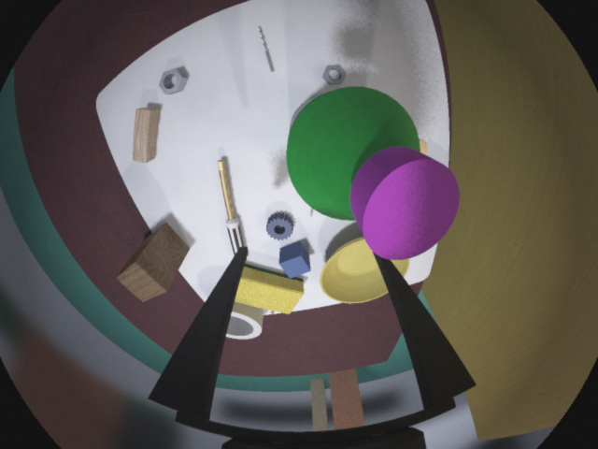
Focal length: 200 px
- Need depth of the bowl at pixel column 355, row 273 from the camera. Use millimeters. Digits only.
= 301
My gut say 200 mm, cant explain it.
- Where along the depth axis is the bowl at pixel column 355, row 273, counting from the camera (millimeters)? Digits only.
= 301
